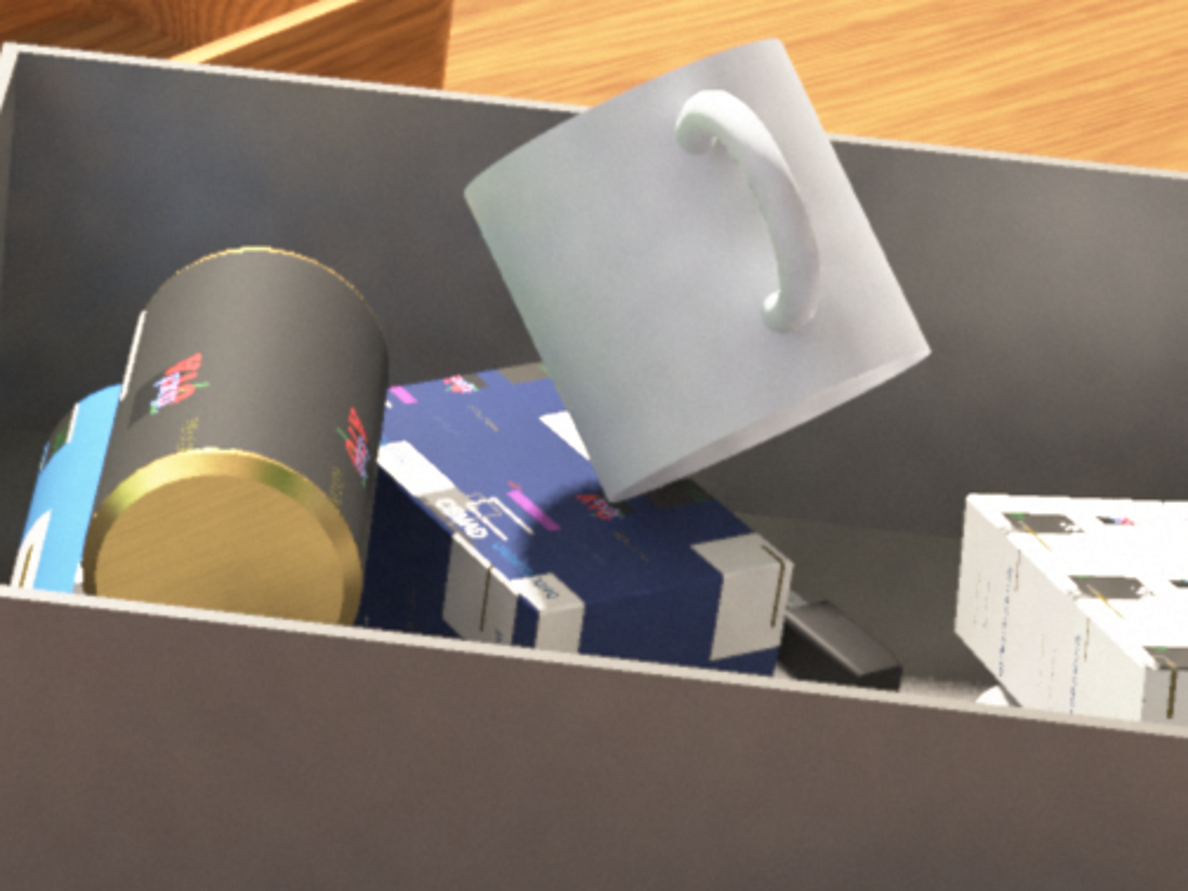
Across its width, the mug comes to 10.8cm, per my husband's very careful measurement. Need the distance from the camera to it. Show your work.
Actual size ≈ 10.8 cm (given)
Endpoints: (535, 342), (852, 190)
Size in the image = √((852 - 535)² + (342 - 190)²) = 352 px
Focal length ≈ 4660 px
Distance = focal length · actual size / size in the image = 4660 · 10.8 / 352 = 143.0 cm
